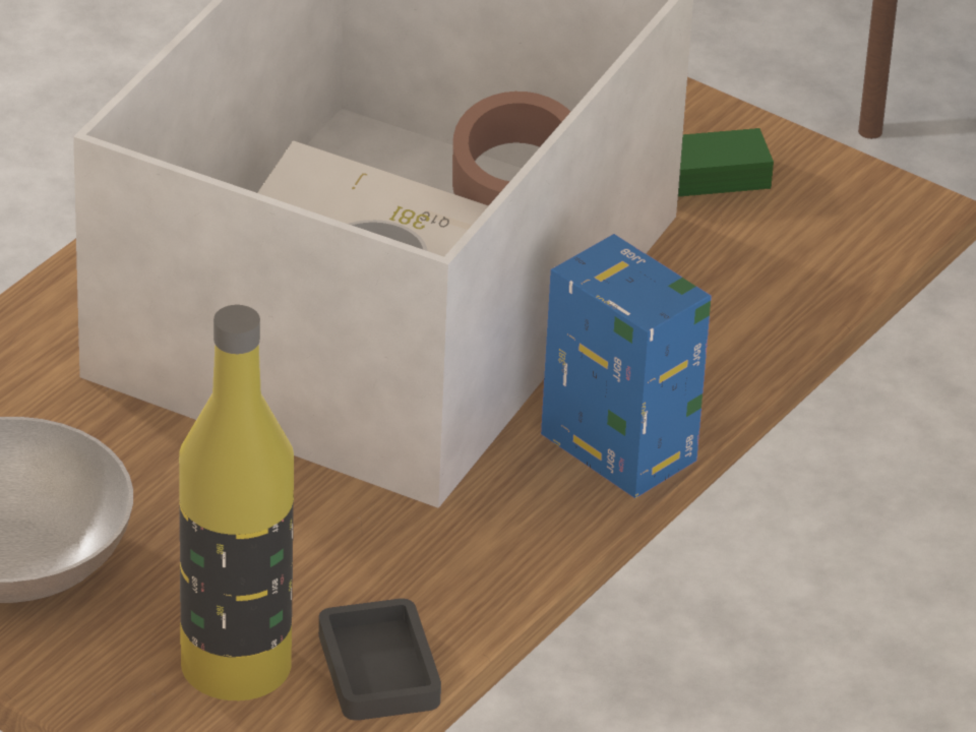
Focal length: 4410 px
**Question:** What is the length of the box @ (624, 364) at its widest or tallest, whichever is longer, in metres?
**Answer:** 0.17 meters

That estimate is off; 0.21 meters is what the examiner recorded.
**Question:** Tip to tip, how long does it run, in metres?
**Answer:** 0.21 meters

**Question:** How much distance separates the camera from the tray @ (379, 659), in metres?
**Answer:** 3.67 meters

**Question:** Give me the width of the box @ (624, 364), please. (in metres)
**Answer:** 0.14 meters

